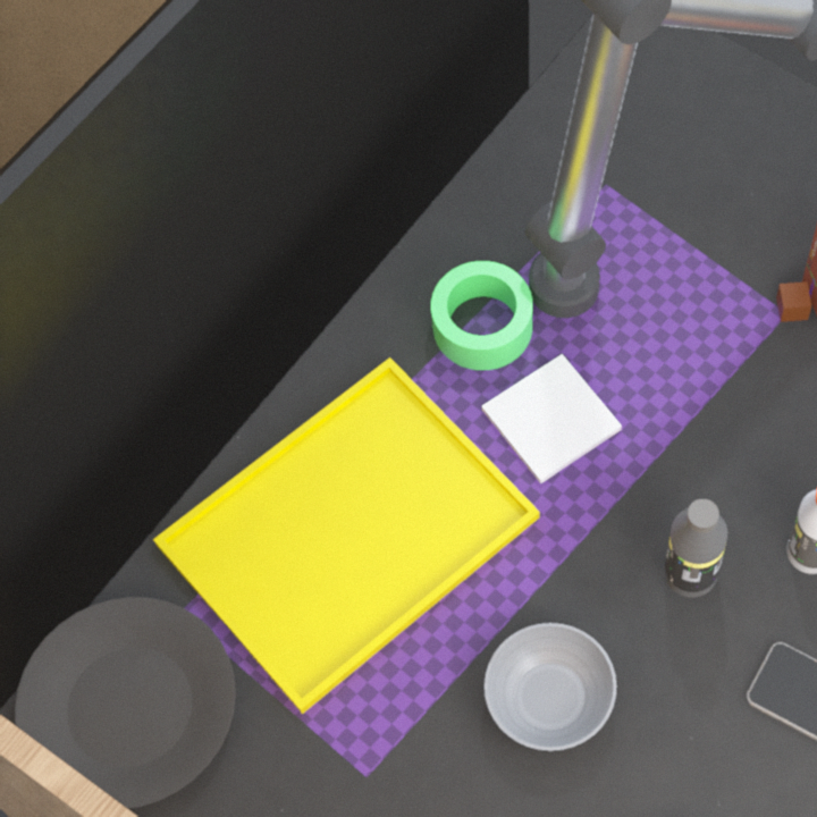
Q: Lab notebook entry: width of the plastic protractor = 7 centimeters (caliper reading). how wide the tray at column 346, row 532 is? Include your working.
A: Depth ≈ 191.1 cm
Opposite edges: (227, 627), (462, 432)
Size in pixels = √((462 − 227)² + (627 − 432)²) = 305 px
Focal length ≈ 1840 px
True size = depth × size in pixels / focal length = 191.1 × 305 / 1840 = 31.7 cm
